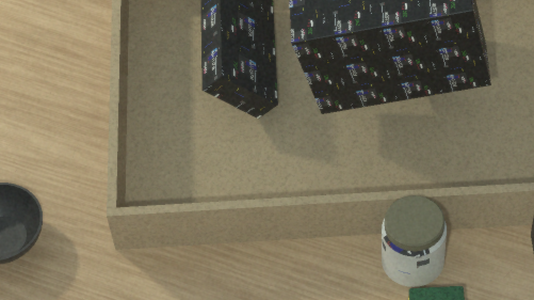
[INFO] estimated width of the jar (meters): 0.07
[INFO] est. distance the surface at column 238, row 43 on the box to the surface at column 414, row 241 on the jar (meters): 0.38
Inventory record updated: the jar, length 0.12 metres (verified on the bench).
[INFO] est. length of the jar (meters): 0.12
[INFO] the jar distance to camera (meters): 1.91
